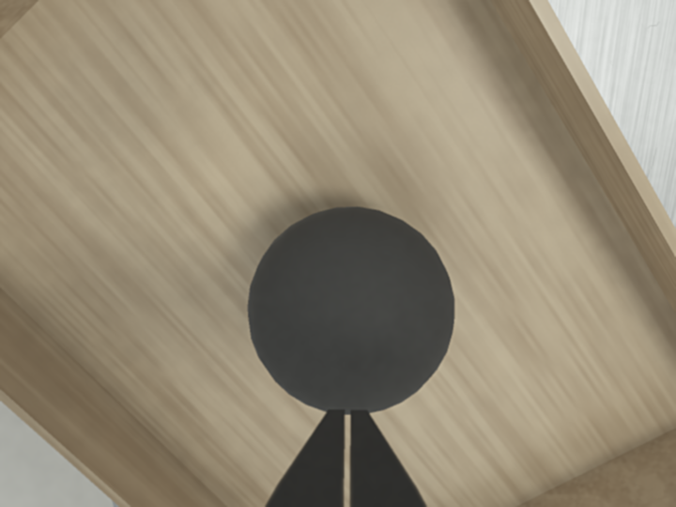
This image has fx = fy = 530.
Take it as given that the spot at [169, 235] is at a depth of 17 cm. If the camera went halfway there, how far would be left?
8.5 cm
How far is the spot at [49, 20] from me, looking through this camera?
approx. 14.8 cm
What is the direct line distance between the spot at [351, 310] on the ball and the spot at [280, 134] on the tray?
approx. 6.6 cm
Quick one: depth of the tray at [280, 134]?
approx. 15.7 cm
